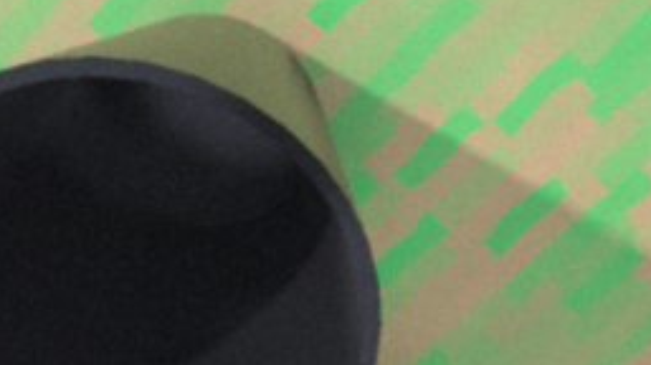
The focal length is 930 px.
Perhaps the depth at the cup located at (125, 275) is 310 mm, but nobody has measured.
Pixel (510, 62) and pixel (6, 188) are 134 mm apart.
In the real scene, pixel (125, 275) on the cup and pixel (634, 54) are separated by 147 mm, point to point.
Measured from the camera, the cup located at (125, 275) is 235 mm away.
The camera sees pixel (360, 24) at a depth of 251 mm.
